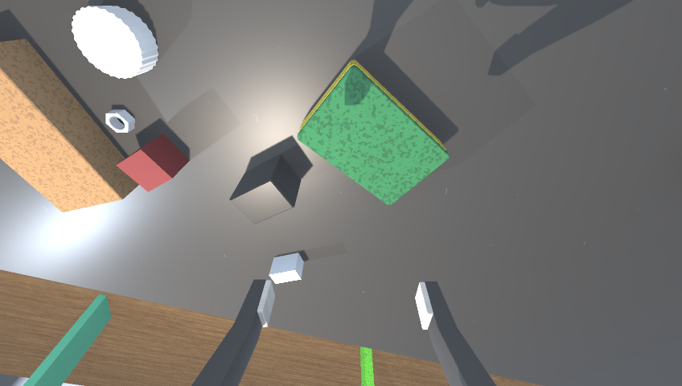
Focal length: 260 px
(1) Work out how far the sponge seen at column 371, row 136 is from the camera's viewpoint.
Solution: 0.193 m, roughly.
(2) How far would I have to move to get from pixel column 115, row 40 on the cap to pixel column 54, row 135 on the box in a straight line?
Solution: 0.09 m
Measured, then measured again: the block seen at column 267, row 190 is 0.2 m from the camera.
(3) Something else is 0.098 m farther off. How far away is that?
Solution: It works out to 0.298 m.
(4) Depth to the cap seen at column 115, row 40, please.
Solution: Depth: 0.162 m.
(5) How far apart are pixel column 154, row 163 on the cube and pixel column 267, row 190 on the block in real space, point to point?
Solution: Straight line: 0.089 m.
